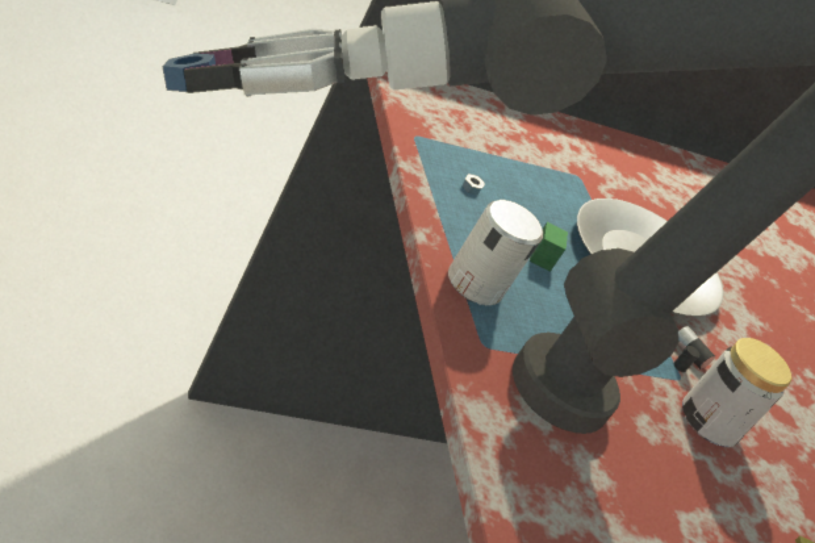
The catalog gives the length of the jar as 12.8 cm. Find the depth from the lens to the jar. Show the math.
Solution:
Physical size: about 12.8 cm (as stated)
Edges: (698, 434), (773, 351)
Size in pixels = sqrt((773 - 698)^2 + (434 - 351)^2) = 112 px
Focal length: about 1040 px
Depth = focal length * physical size / size in pixels = 1040 * 12.8 / 112 = 118.9 cm
